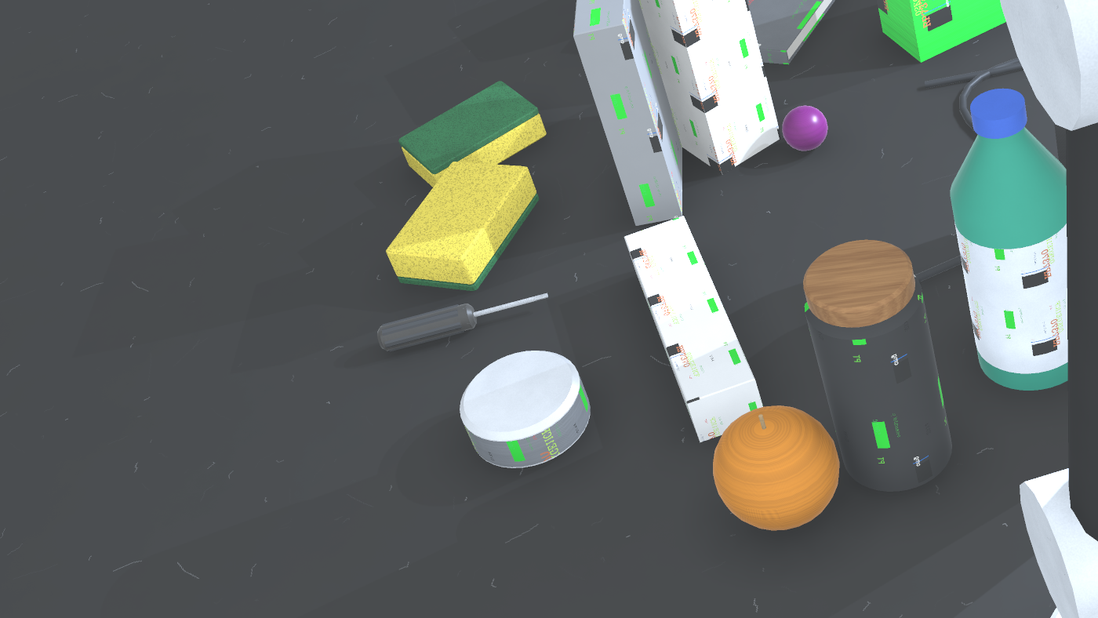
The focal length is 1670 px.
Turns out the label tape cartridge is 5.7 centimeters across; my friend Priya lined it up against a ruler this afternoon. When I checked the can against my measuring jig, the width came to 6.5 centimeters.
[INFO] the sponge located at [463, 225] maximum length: 9.4 centimeters
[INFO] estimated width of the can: 6.5 centimeters
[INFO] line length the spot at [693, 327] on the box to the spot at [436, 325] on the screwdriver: 16.8 centimeters
